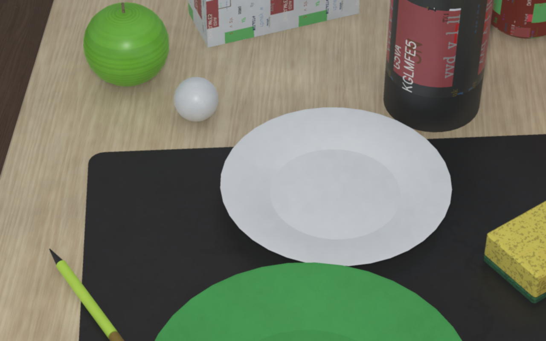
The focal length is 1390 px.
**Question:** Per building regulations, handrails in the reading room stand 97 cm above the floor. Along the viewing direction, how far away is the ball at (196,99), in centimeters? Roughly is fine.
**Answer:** About 122 cm

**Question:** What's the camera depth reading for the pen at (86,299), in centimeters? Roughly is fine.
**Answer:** About 108 cm

